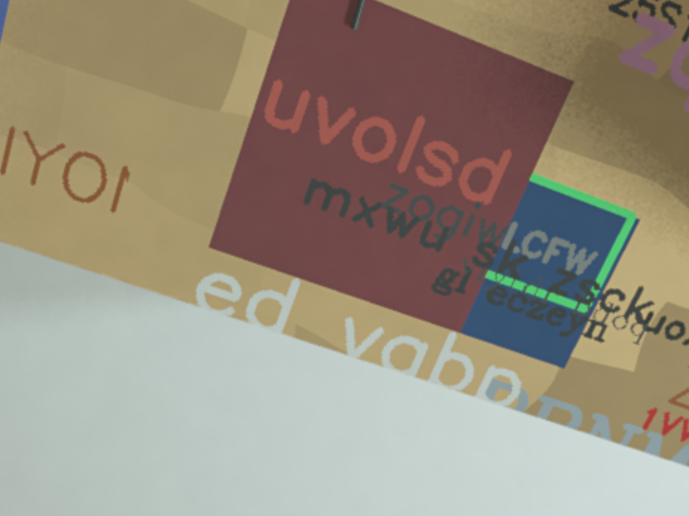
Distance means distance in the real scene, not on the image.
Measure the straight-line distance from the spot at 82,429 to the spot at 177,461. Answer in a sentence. In the real scene, the spot at 82,429 and the spot at 177,461 are separated by 17 cm, point to point.
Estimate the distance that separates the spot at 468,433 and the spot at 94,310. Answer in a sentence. The 3D distance between the spot at 468,433 and the spot at 94,310 comes to 66 cm.
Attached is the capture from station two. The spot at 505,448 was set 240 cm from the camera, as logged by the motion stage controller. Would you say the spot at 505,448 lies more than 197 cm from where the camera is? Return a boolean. True
